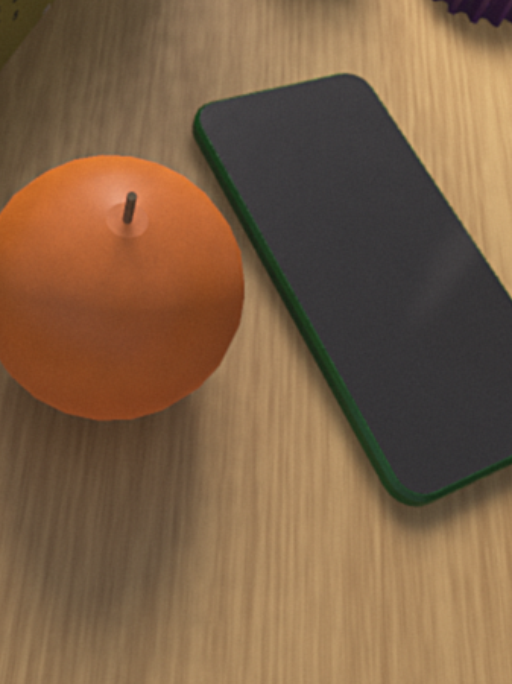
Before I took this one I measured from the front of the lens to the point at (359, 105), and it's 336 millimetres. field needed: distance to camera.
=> 336 millimetres
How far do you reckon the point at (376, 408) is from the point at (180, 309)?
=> 87 millimetres
